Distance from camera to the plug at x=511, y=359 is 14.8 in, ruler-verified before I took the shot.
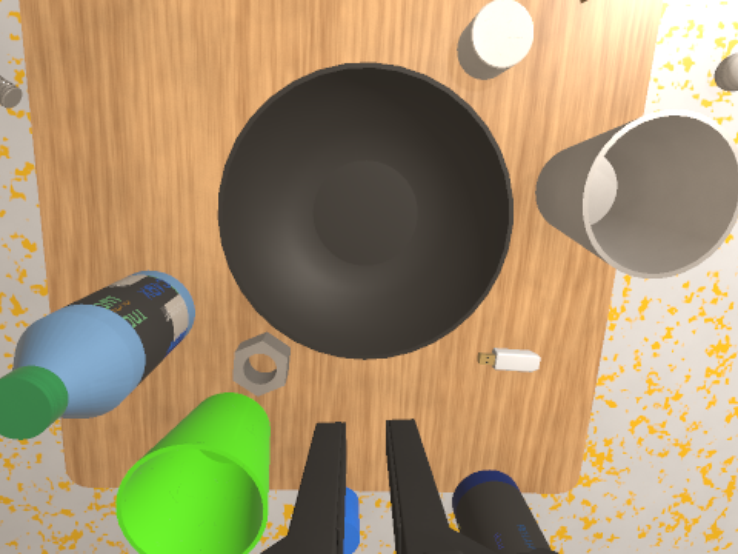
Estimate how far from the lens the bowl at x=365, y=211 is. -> About 13.9 in.
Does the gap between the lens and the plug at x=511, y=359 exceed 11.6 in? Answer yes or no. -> Yes.
